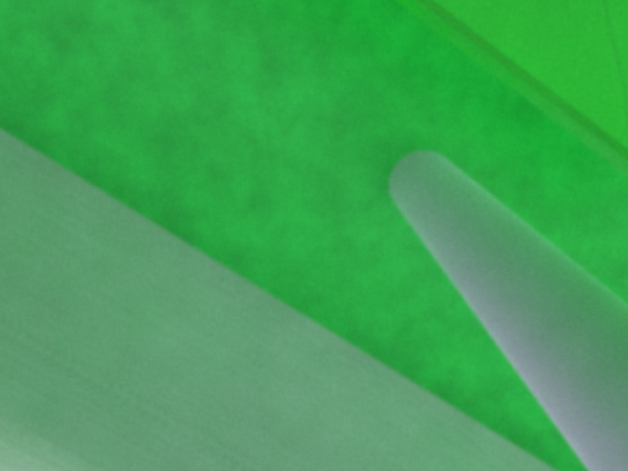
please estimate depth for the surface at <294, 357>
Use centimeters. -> 88 cm
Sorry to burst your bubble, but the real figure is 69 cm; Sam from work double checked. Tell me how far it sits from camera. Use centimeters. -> 69 cm
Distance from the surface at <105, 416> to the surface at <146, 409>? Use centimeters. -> 4 cm
